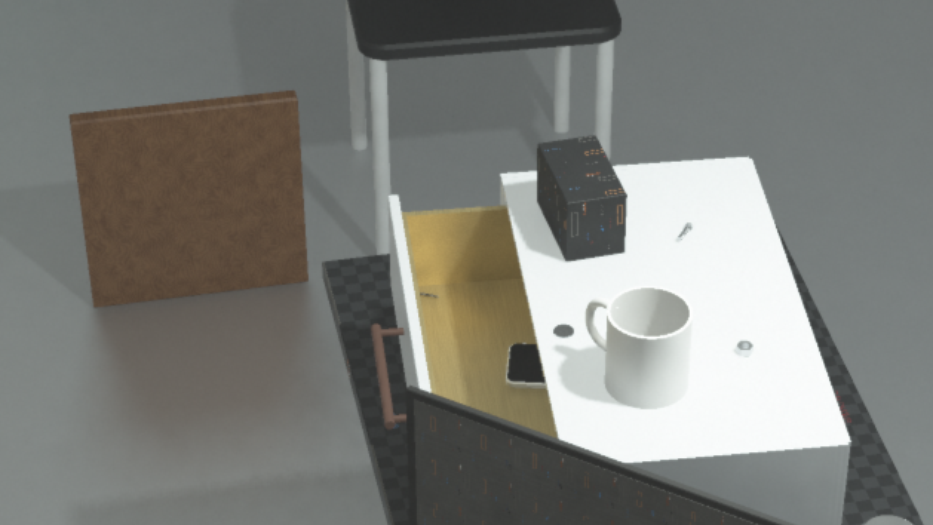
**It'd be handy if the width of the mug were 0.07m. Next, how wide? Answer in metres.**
About 0.09m

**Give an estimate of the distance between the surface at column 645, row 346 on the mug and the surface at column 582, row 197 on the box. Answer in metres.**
About 0.27m

